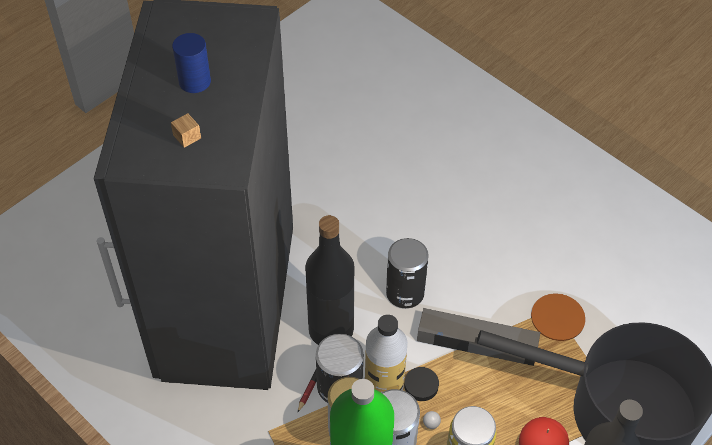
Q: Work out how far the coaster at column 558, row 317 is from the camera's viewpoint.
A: 186 cm
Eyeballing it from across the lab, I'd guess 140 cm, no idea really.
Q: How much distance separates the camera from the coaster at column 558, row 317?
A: 186 cm
